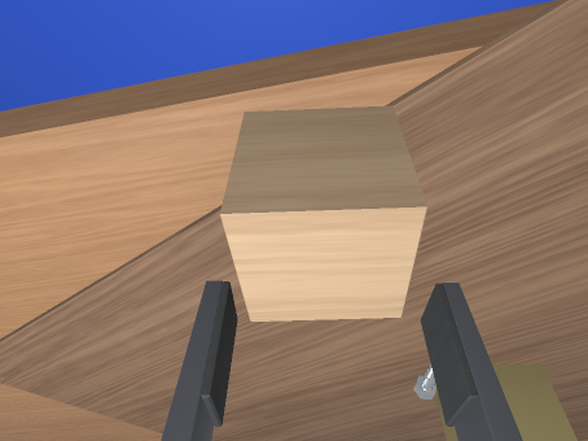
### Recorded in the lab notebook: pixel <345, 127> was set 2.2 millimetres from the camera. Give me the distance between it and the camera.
I think there's been a mix-up: it looks like 104 millimetres, not 2.2 millimetres.

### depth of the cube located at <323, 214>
Approximately 82 millimetres

